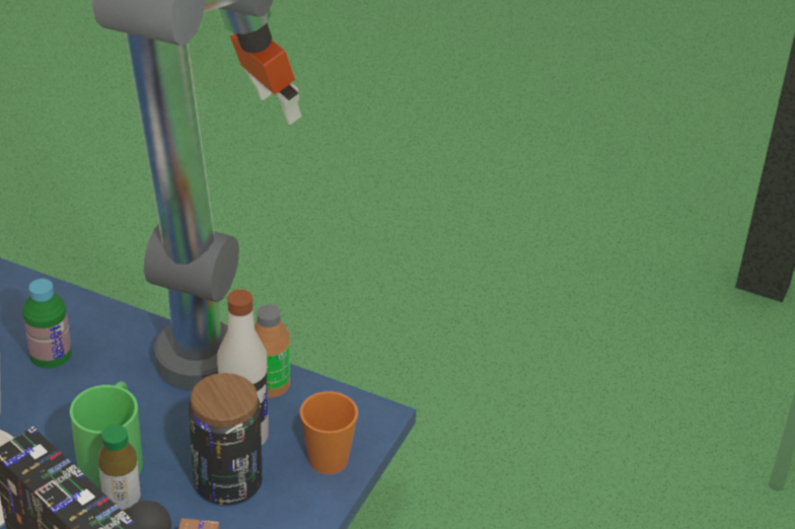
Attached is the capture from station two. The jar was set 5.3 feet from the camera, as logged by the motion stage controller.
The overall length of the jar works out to 0.5 feet.
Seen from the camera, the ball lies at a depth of 5.3 feet.
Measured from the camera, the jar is 5.3 feet away.
